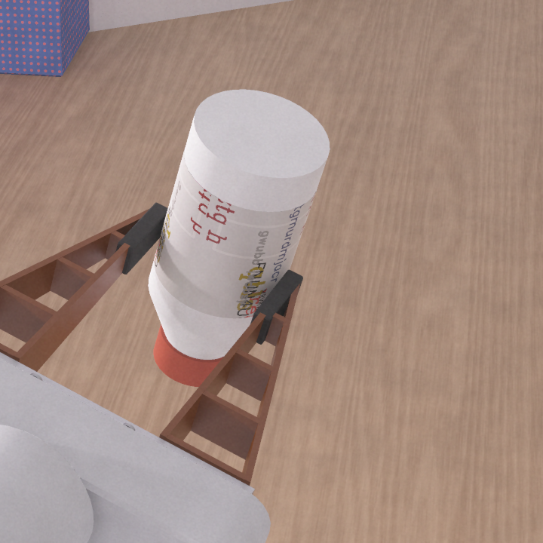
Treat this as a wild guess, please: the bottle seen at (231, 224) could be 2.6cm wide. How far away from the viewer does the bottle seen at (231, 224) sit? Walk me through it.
Physical size ≈ 4.7 cm
Opposite edges: (165, 218), (292, 260)
Apparent size = √((292 - 165)² + (260 - 218)²) = 134 px
Focal length ≈ 1950 px
Distance = focal length · physical size / apparent size = 1950 · 4.7 / 134 = 68.4 cm
